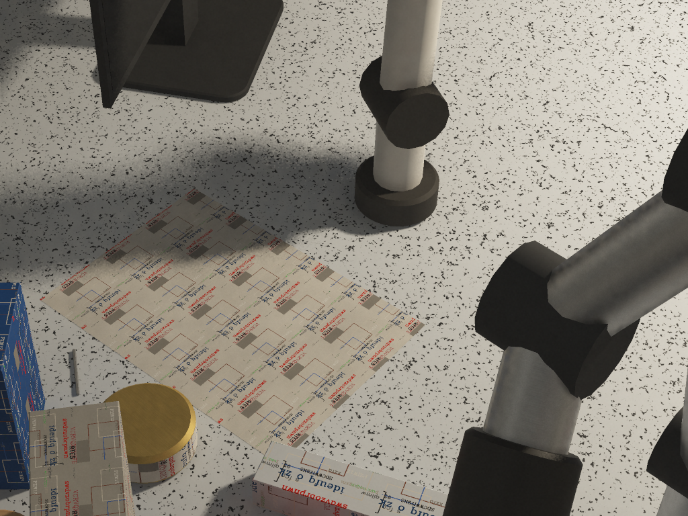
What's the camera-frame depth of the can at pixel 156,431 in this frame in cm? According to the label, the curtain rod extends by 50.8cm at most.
104.5cm

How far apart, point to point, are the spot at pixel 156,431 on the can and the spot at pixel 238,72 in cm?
53.5cm

